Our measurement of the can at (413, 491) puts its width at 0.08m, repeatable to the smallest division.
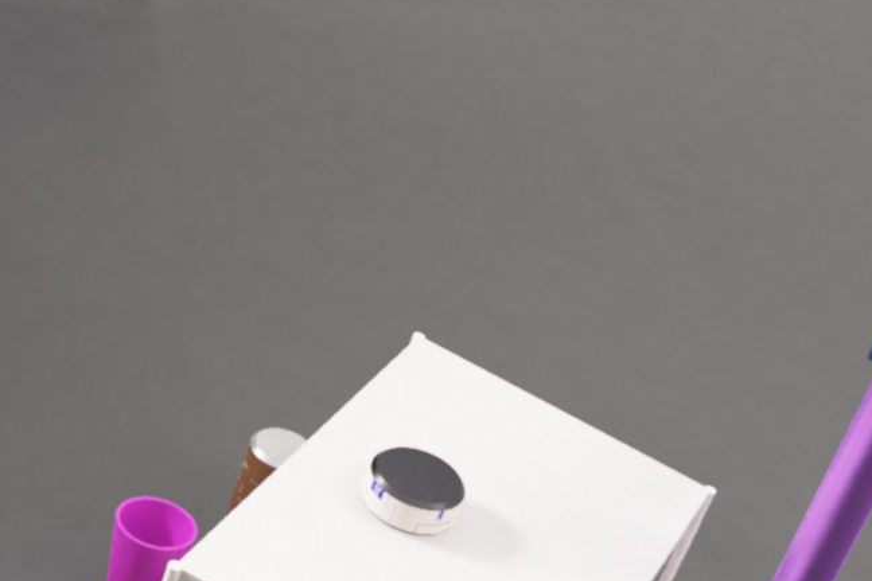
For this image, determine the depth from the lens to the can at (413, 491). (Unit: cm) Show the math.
Actual size = 8.0 cm (given)
Edge pixels: (368, 473), (459, 509)
Size in the image = √((459 - 368)² + (509 - 473)²) = 98 px
Focal length ≈ 2150 px
Depth = focal length · actual size / size in the image = 2150 · 8.0 / 98 = 175.5 cm
